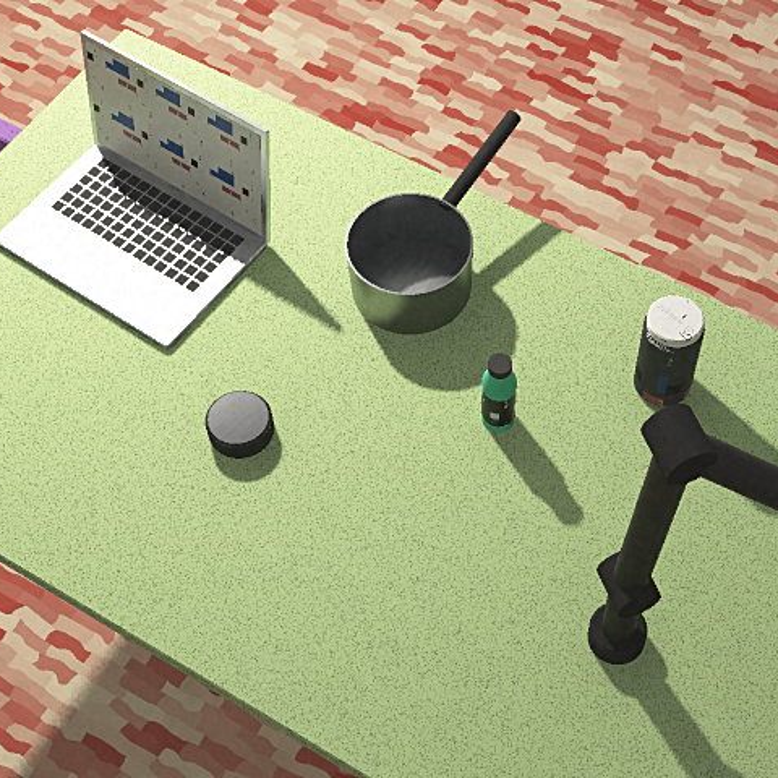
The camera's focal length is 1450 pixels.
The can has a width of 0.08 m.
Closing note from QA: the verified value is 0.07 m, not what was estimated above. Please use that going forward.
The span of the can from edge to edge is 0.07 m.
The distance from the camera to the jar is 1.48 m.
